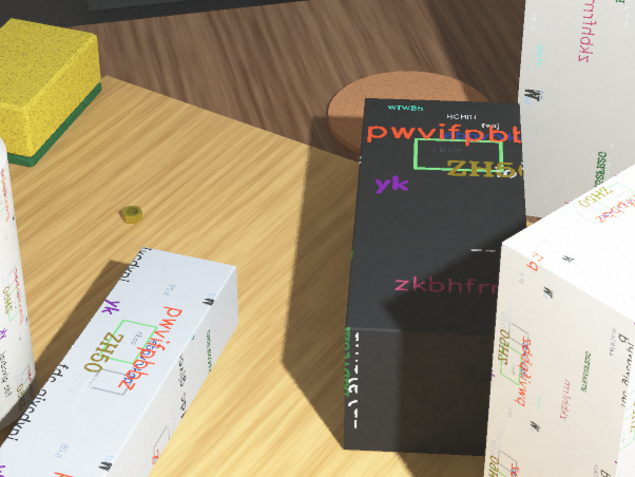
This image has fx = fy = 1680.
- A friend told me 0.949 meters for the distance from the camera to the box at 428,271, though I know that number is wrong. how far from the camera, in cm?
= 74.2
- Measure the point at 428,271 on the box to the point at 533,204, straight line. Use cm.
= 16.9
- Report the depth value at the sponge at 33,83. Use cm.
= 93.3
